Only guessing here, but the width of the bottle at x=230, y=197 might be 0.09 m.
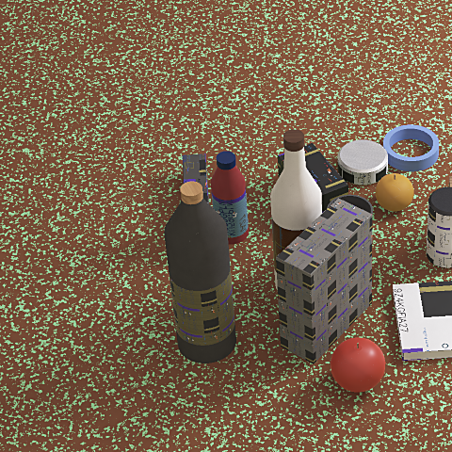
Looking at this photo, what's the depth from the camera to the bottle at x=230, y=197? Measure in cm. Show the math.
True span ≈ 5.2 cm
Opposite edges: (211, 198), (244, 196)
Apparent span = √((244 - 211)² + (198 - 196)²) = 33 px
Focal length ≈ 1520 px
Distance = focal length · true span / apparent span = 1520 · 5.2 / 33 = 239.5 cm
